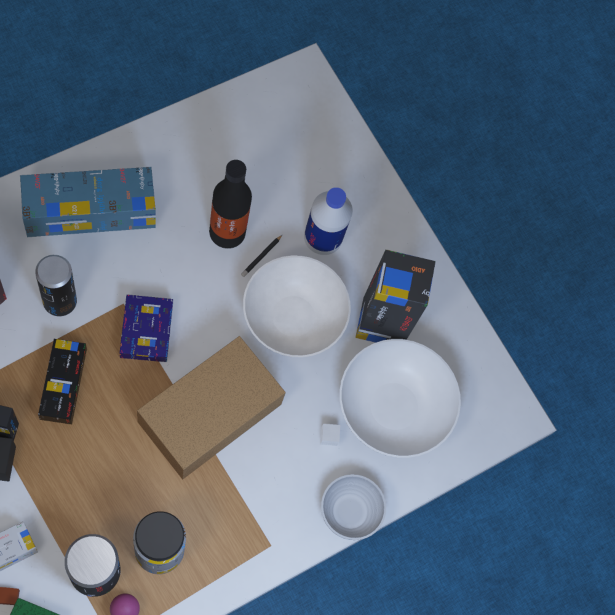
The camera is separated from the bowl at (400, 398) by 1.92 m.
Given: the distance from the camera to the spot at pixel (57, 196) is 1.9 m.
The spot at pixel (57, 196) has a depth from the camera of 1.9 m.
